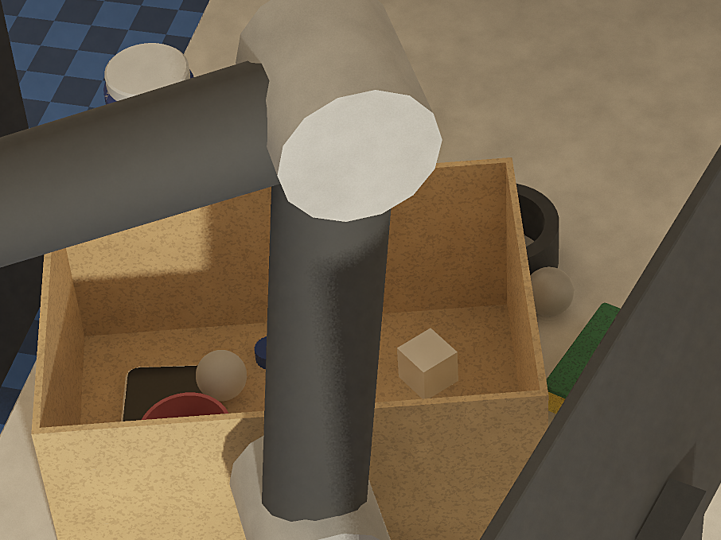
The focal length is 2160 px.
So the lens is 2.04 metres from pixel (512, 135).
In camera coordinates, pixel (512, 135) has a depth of 2.04 metres.
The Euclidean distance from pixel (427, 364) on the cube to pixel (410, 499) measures 0.16 metres.
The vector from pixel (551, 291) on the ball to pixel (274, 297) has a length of 0.53 metres.
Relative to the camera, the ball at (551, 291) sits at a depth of 1.84 metres.
